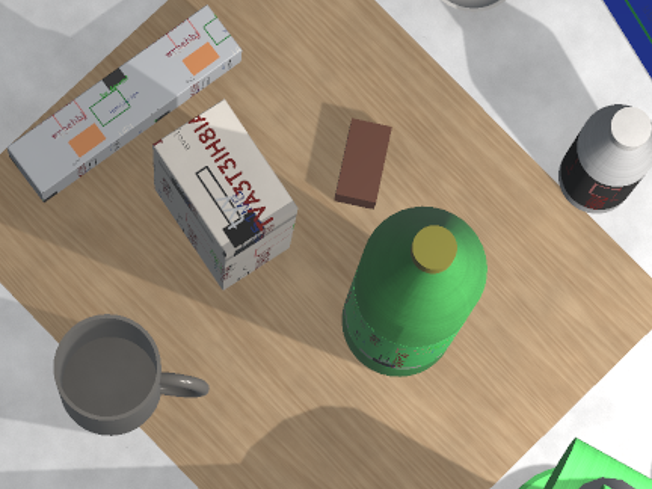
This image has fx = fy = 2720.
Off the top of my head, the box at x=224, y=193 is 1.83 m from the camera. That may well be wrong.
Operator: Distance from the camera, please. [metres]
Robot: I'd estimate 1.97 m.
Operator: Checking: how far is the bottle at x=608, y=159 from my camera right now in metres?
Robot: It's roughly 2.01 m from the lens.
